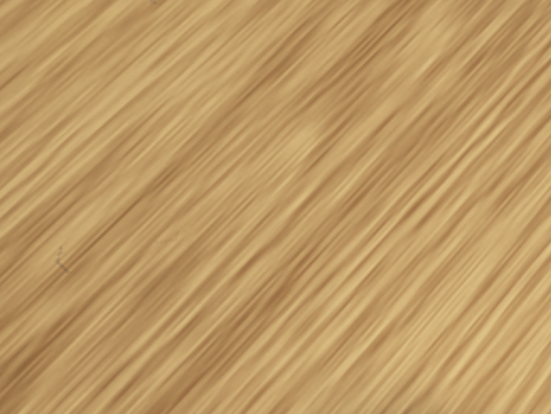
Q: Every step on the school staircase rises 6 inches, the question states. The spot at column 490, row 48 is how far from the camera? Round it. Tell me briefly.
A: Looks like 10 inches.
